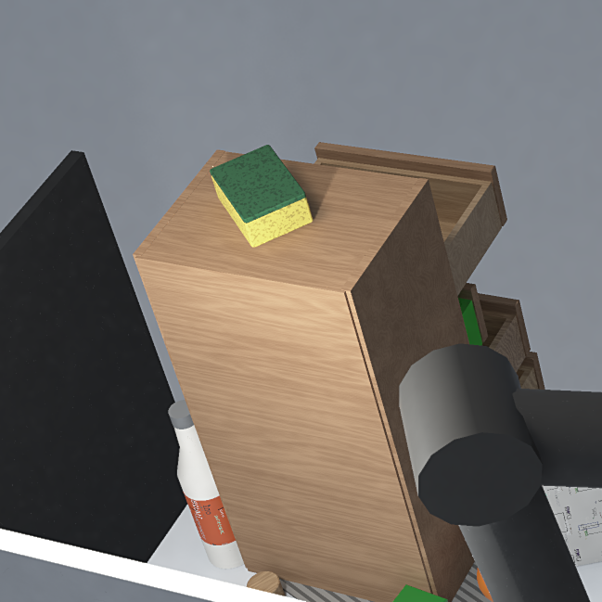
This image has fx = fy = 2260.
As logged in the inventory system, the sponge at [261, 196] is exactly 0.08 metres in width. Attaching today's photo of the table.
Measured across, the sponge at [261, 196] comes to 0.08 metres.
